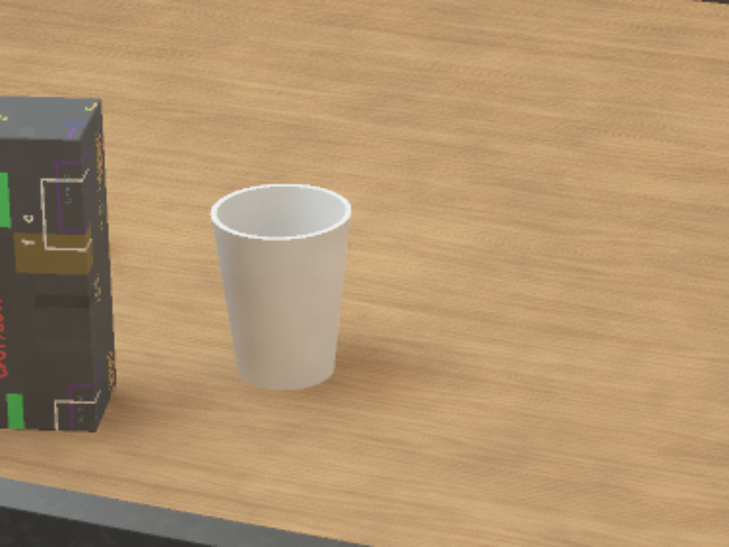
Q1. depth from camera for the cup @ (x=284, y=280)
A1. 1.8 meters

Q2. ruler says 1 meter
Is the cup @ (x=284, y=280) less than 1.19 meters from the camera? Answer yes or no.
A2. Yes

